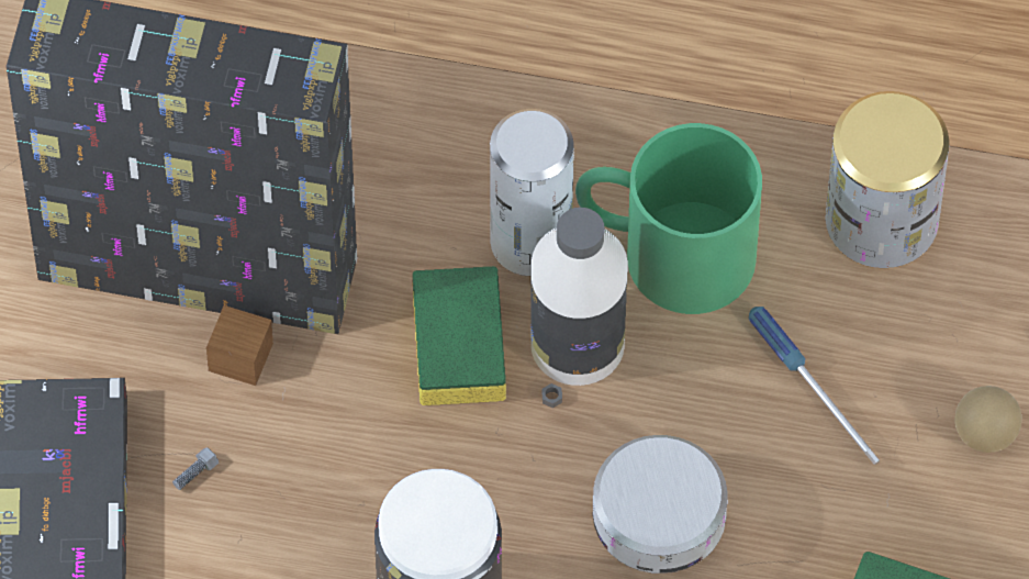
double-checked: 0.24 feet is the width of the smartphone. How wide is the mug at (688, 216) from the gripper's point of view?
It's about 0.3 feet across.
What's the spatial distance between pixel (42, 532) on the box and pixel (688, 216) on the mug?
approx 1.6 feet
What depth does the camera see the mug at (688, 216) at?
It's 12.4 feet away.
